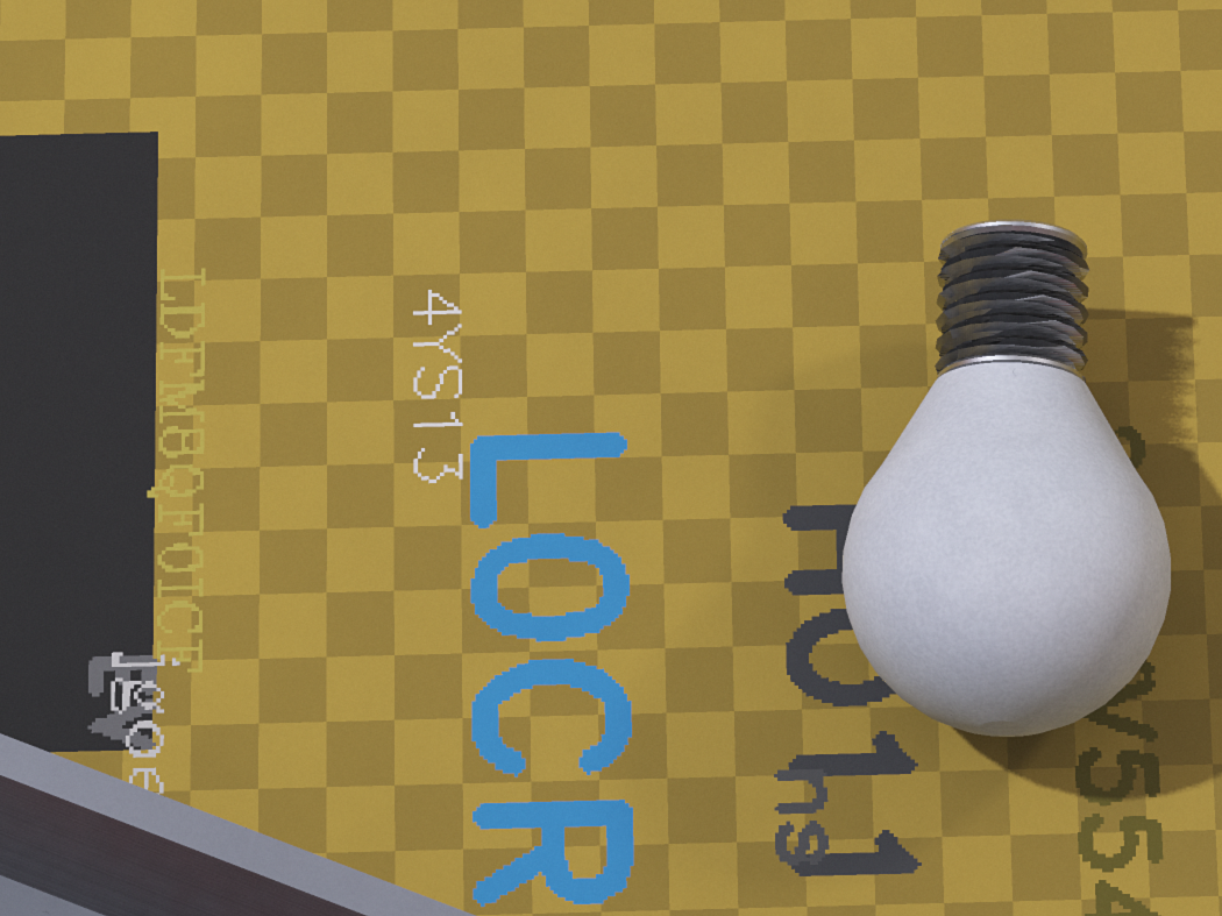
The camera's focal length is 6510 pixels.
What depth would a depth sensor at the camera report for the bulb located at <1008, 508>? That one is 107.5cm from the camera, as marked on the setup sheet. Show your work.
Depth ≈ 107.5 cm (given)
Answer: 107.5 cm
